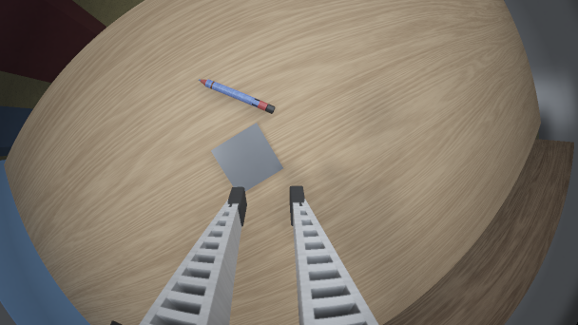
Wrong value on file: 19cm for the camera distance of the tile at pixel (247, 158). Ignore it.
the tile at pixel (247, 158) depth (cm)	22
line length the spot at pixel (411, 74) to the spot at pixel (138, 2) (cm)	149
